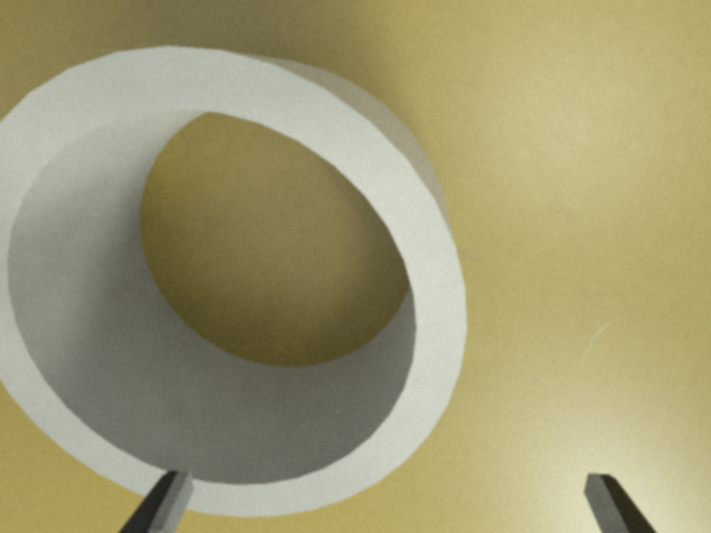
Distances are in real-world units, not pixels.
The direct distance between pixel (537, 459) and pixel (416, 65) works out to 4.8 in.
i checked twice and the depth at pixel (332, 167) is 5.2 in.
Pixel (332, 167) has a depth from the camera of 5.2 in.
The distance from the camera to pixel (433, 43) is 4.7 in.
